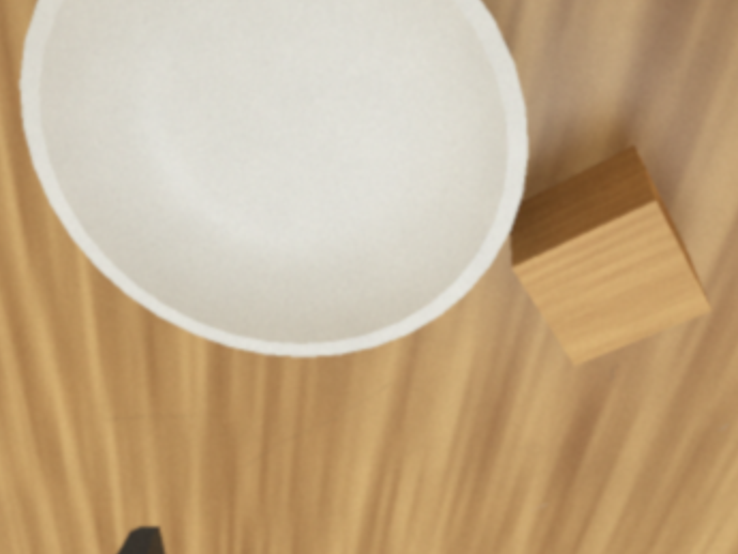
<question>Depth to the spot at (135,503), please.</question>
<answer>216 millimeters</answer>
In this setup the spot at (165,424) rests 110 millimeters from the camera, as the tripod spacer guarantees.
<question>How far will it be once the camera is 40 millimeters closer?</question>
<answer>70 millimeters</answer>
